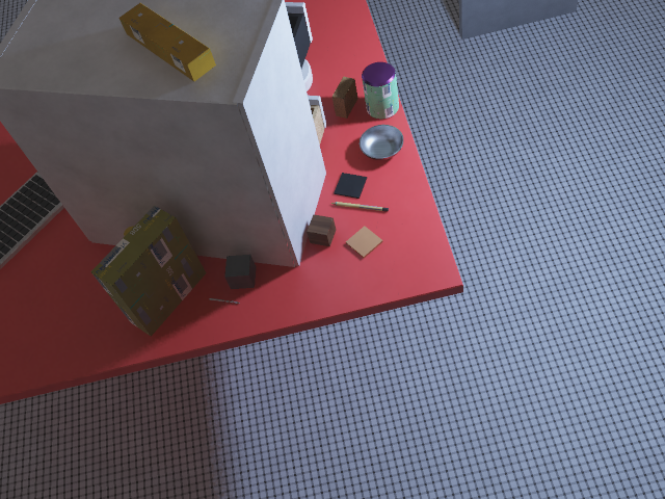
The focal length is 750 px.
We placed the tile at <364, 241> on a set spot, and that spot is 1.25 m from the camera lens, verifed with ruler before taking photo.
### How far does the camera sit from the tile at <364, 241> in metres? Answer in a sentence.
The camera is 1.25 m from the tile at <364, 241>.

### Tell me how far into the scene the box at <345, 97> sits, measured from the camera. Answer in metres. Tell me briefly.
1.38 m from the camera.

